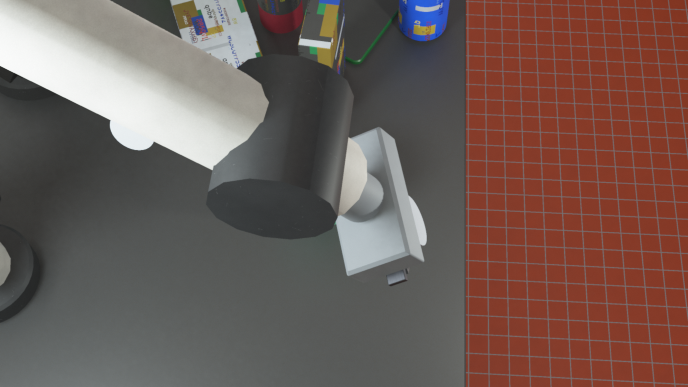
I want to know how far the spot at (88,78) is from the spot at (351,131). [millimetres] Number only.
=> 647
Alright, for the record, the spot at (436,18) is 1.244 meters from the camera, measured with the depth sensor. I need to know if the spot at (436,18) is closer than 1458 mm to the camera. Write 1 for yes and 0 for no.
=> 1
